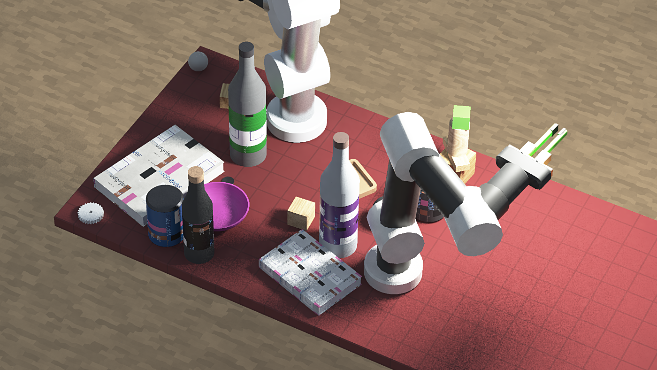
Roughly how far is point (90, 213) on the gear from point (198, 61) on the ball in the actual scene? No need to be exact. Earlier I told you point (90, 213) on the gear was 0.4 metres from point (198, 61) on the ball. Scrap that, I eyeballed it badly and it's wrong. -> 0.5 metres
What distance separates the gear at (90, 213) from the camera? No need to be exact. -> 4.1 metres
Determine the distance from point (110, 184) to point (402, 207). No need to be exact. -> 0.7 metres
